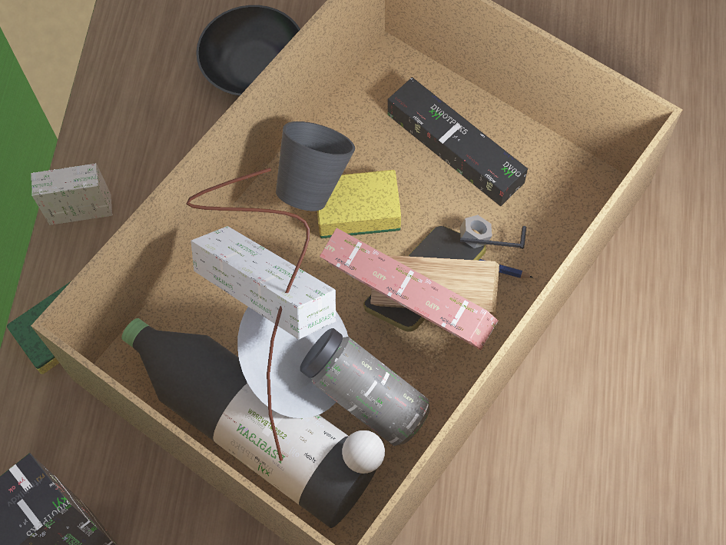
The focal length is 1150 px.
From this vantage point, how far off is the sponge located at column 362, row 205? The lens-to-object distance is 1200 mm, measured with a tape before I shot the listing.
The camera is 1200 mm from the sponge located at column 362, row 205.
